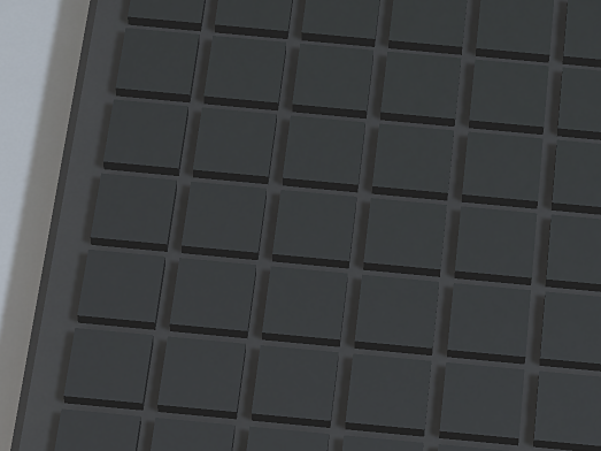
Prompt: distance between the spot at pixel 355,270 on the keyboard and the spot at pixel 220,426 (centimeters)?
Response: 4.7 centimetres.

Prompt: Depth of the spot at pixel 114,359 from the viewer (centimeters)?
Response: 64.2 centimetres.

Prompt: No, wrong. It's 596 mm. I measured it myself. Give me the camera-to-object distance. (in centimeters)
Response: 59.6 centimetres.

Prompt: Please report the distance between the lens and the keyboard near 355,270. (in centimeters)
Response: 61 centimetres.

